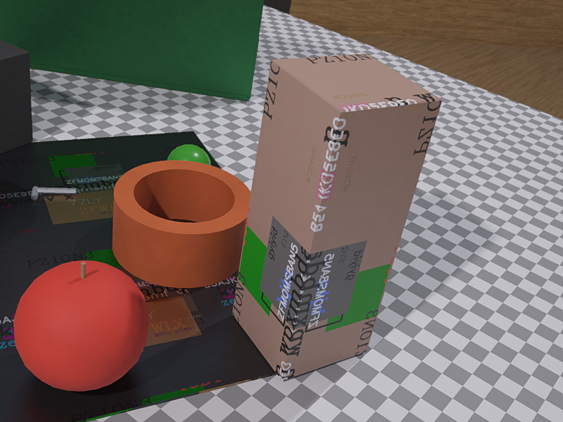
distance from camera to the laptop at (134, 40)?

29.9 inches

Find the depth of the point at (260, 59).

36.6 inches

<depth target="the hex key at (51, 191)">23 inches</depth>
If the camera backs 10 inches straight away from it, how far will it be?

33 inches

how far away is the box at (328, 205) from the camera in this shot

14.9 inches

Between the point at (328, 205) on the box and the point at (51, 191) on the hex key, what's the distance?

11.9 inches

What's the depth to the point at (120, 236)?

20 inches

